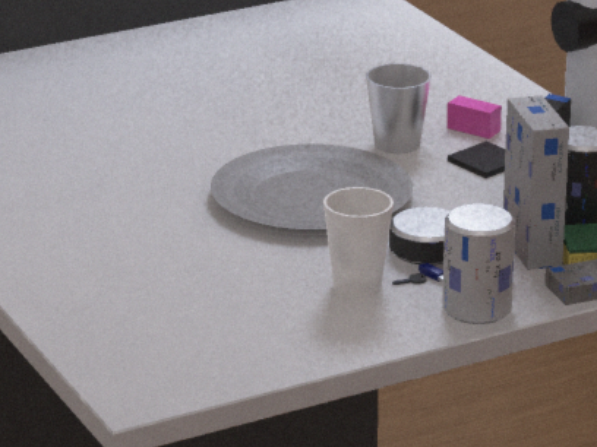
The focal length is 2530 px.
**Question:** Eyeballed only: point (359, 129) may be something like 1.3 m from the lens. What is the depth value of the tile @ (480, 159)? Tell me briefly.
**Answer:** Roughly 3.04 m.

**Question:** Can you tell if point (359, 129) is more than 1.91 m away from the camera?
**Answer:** Yes.

